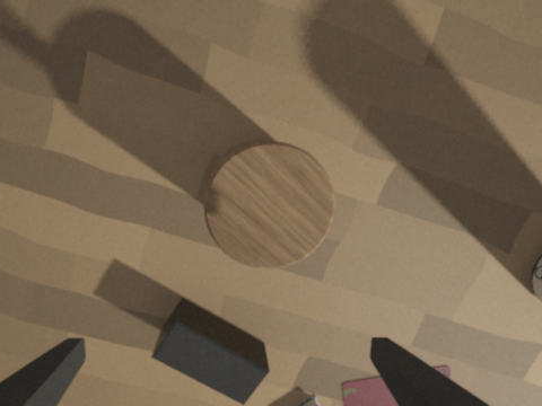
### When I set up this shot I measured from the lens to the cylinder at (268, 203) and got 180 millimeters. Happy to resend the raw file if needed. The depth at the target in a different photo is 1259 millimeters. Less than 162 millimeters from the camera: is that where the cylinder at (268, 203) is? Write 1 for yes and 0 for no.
0

